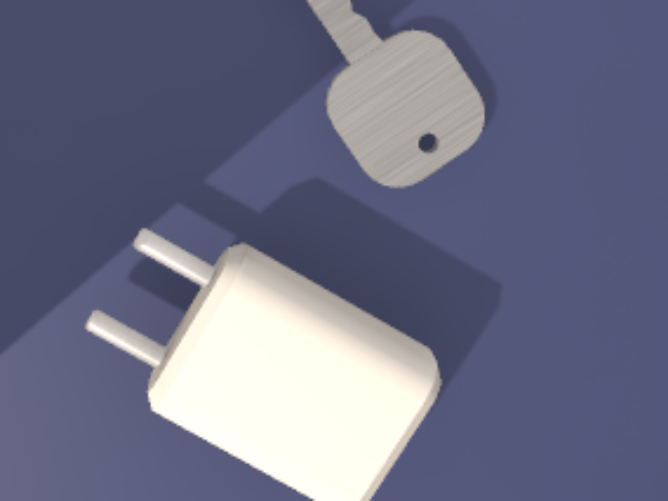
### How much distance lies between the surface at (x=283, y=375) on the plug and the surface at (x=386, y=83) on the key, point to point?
Estimated: 59 mm.

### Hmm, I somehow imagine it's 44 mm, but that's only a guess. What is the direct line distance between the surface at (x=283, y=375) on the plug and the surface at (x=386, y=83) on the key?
About 59 mm apart.

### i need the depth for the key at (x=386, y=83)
The camera is 213 mm from the key at (x=386, y=83).

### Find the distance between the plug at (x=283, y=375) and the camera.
Around 207 mm.

